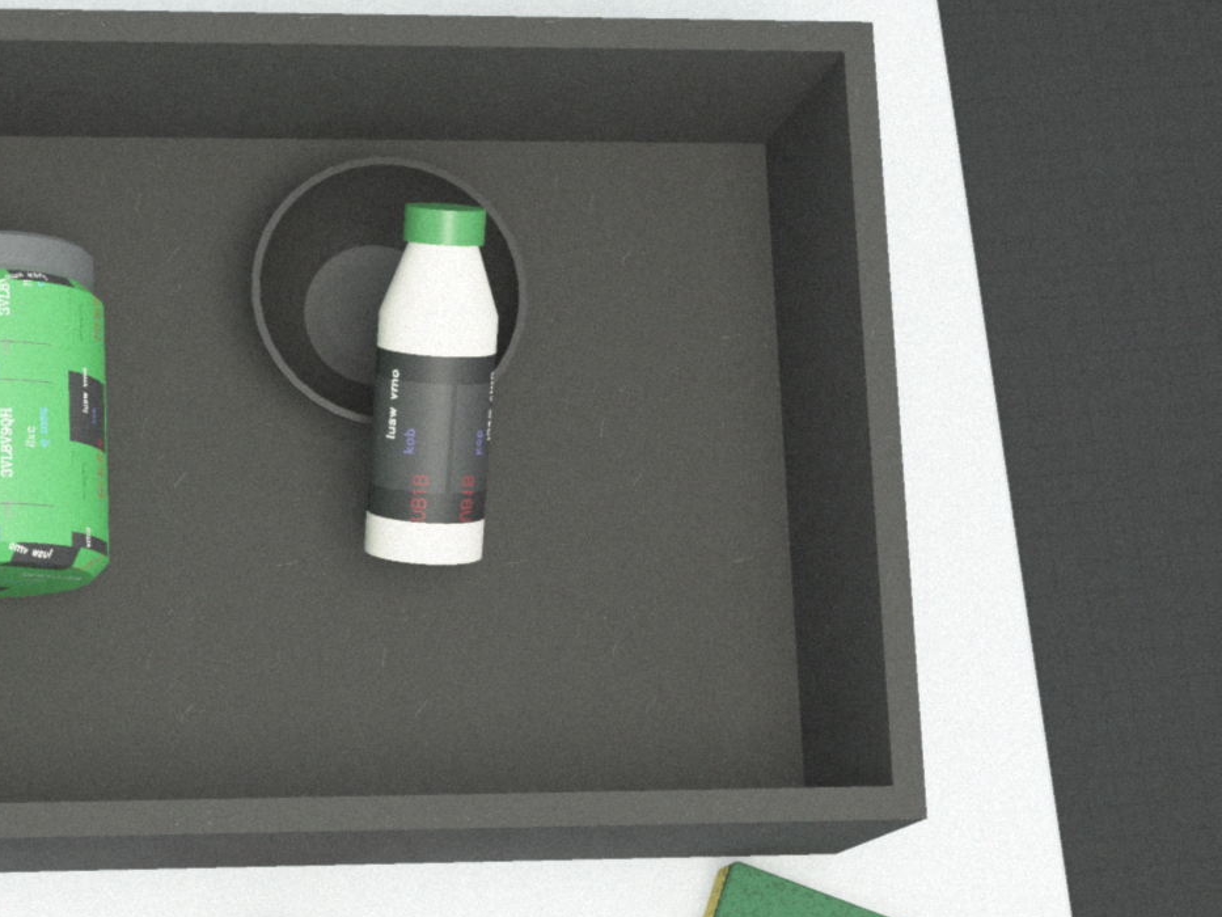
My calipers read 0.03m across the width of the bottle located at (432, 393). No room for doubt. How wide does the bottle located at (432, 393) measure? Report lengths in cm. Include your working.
Real span ≈ 3.0 cm (given)
There's nothing to calculate: the width is 3.0 cm.
